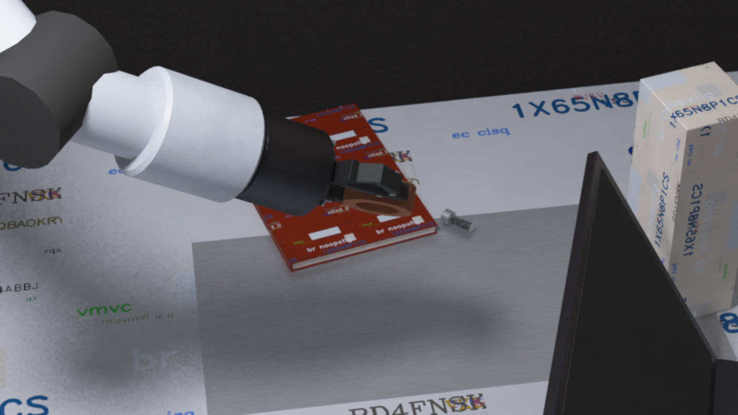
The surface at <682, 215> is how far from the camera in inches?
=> about 49.7 in
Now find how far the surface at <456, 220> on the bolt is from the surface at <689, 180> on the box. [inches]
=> about 9.9 in
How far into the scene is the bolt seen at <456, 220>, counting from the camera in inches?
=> about 56.3 in
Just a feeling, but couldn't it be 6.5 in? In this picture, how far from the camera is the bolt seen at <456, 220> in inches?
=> about 56.3 in
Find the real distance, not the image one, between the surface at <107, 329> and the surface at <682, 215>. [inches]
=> about 18.3 in
